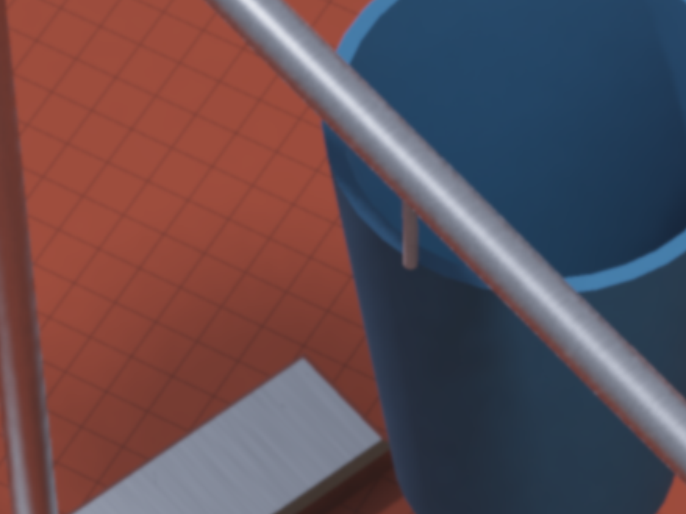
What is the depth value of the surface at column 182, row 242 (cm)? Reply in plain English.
Its depth is about 136.9 centimetres.
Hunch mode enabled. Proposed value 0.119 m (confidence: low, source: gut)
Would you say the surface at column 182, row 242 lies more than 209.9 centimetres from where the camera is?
No.
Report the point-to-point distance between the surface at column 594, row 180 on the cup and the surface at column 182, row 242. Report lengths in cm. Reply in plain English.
Somewhere around 27.1 centimetres.
